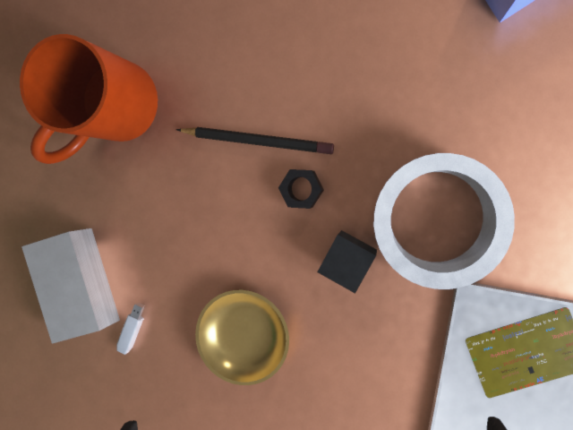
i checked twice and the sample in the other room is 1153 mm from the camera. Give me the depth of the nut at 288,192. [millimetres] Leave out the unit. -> 395
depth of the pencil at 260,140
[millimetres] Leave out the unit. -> 404
